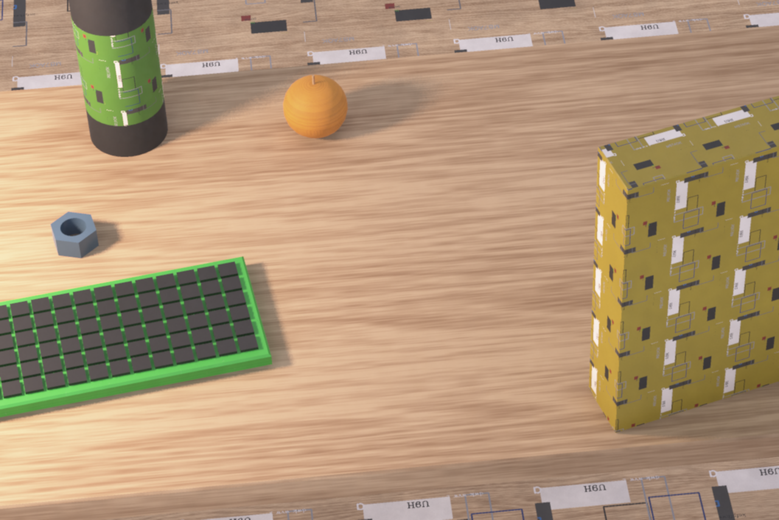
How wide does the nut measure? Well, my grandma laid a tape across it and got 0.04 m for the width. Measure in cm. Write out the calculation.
True size = 4.0 cm (from the question)
So the width is 4.0 cm.
